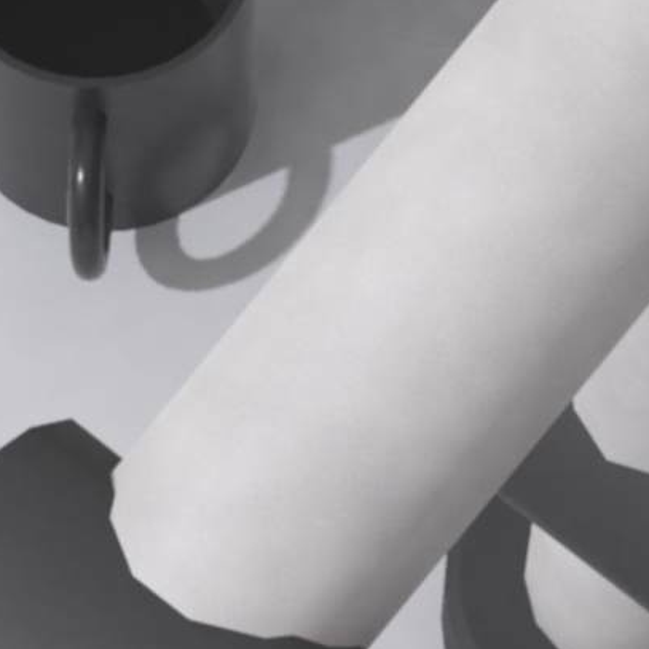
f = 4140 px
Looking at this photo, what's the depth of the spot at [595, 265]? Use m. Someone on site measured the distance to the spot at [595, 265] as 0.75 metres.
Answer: 0.75 metres
